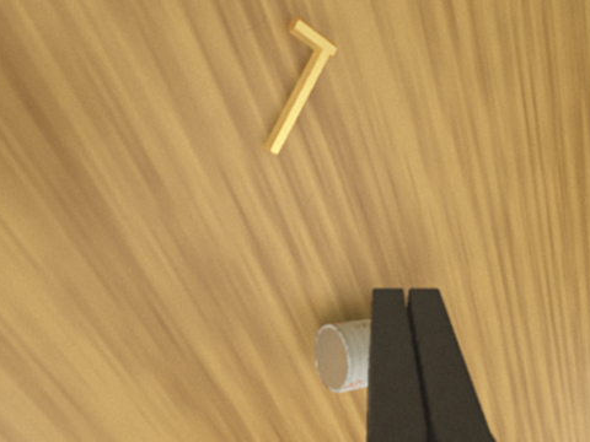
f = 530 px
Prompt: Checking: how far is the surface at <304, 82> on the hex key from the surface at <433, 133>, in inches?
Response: It comes to 3.2 in.

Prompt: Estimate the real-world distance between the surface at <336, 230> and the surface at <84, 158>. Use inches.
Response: Just about 4.6 in.

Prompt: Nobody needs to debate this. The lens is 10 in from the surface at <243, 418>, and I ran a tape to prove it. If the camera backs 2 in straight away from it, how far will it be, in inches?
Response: Going by the figure you gave, it's 12 in.

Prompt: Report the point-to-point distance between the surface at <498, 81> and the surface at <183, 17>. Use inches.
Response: I get 6.3 in.

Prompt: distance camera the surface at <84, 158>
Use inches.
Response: The depth is 7.3 in.

